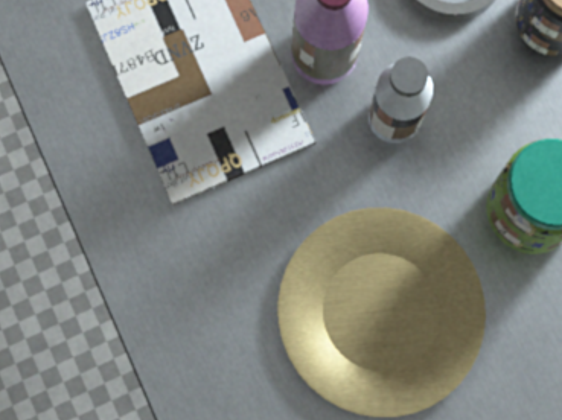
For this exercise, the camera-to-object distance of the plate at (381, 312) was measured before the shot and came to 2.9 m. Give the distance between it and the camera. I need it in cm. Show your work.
Depth = 290.0 cm (given)
No estimate is needed, so the answer is 290.0 cm.
